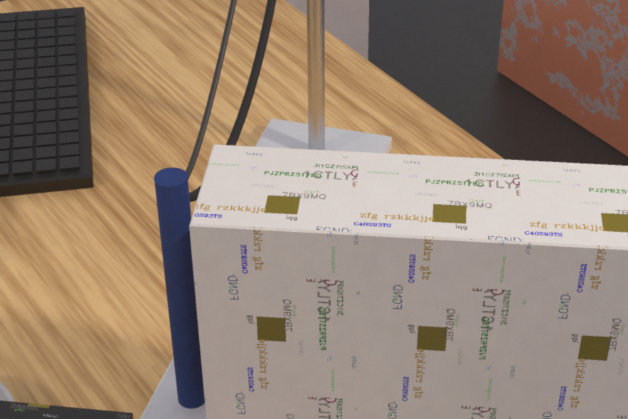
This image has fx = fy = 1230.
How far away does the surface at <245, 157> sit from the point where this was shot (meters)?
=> 0.512 meters
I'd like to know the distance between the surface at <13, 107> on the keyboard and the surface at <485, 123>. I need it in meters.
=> 1.38 meters
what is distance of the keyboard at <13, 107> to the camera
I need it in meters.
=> 1.099 meters
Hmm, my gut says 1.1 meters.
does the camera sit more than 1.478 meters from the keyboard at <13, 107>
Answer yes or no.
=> no
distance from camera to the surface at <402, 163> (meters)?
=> 0.508 meters
